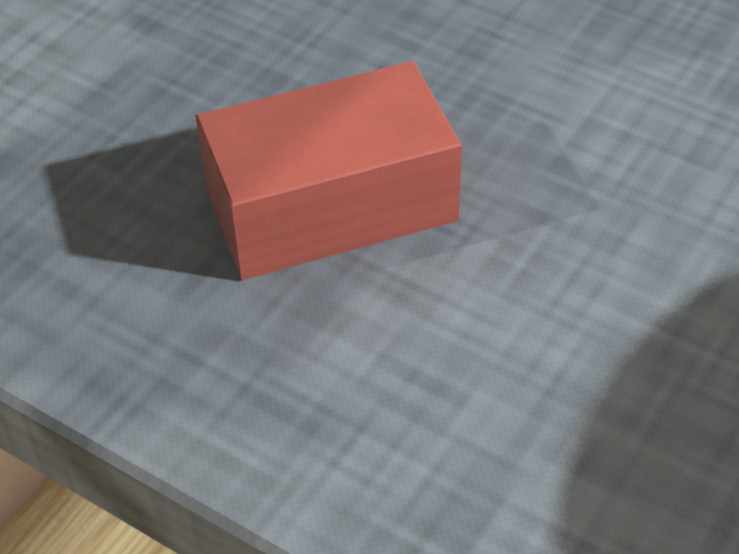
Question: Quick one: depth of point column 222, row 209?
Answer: approximately 34.2cm

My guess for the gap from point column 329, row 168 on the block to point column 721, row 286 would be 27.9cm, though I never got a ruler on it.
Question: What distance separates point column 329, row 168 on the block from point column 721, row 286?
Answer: approximately 9.9cm

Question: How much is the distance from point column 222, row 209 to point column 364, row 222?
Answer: approximately 3.5cm

